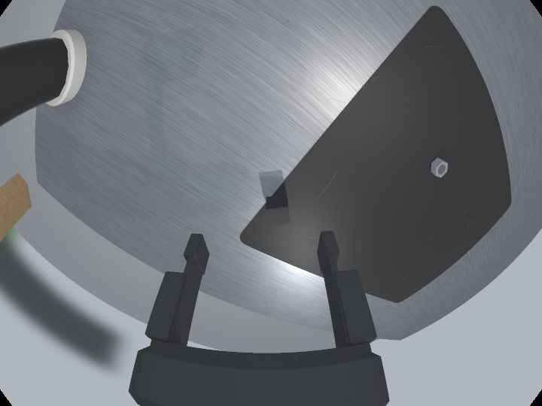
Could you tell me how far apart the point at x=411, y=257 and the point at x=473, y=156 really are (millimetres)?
~187 mm
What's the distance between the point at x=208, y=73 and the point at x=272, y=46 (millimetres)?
~56 mm
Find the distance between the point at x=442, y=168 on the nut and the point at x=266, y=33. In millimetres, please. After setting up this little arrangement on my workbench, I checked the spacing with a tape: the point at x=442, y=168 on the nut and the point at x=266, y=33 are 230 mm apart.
230 mm
